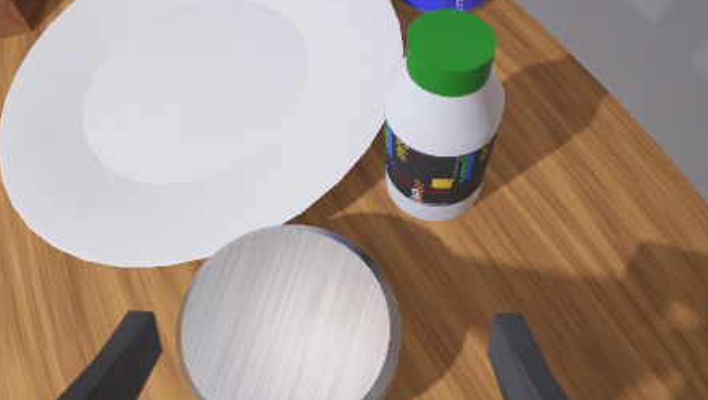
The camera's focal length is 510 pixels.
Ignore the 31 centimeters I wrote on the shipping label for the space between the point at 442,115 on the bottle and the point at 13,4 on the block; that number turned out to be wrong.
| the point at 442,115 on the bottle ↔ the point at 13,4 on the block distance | 33 centimeters |
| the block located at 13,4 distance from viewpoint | 30 centimeters |
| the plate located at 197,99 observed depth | 27 centimeters |
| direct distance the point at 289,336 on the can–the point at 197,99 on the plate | 15 centimeters |
